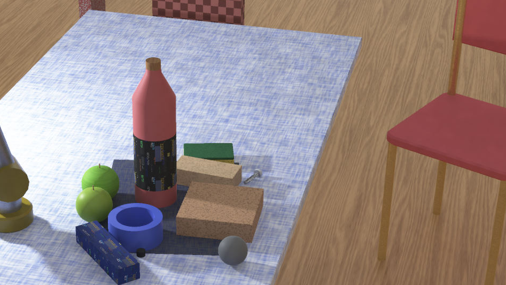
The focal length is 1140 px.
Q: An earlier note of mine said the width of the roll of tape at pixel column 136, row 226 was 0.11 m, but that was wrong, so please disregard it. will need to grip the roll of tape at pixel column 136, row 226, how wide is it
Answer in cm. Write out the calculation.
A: Depth ~ 221.5 cm
Edges: (108, 227), (162, 227)
Size in the image = 162 - 108 = 54 px
Actual size = depth * size in the image / focal length = 221.5 * 54 / 1140 = 10.5 cm
